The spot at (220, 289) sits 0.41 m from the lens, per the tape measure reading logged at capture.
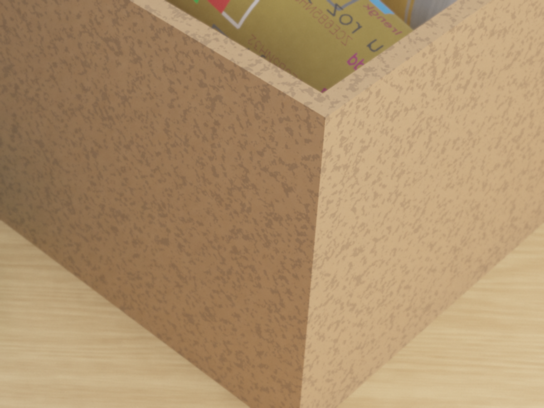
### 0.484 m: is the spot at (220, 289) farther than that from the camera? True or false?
false

